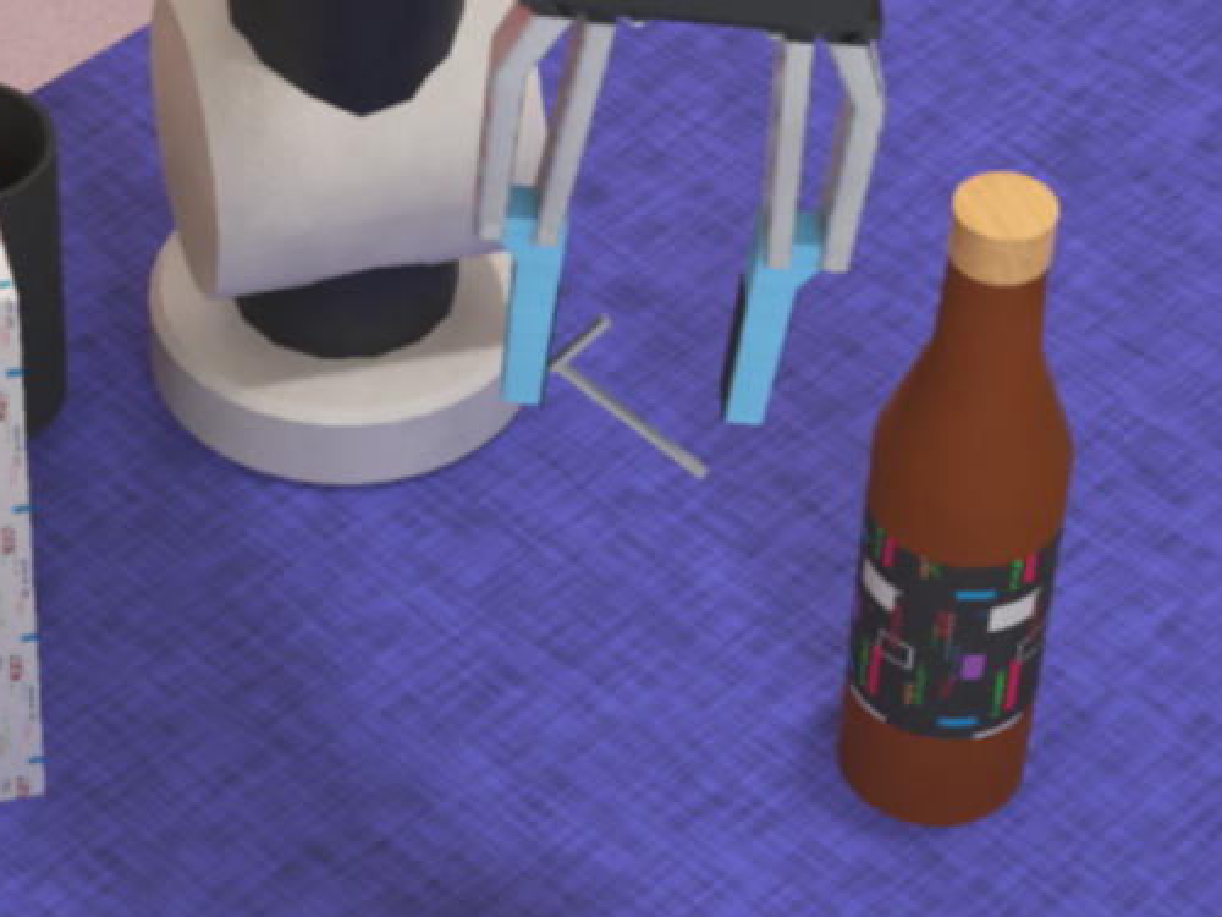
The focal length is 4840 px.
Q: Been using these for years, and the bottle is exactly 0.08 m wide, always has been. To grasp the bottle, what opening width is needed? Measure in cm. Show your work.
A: Actual span: about 8.0 cm, as given
There's nothing to calculate: the width is 8.0 cm.
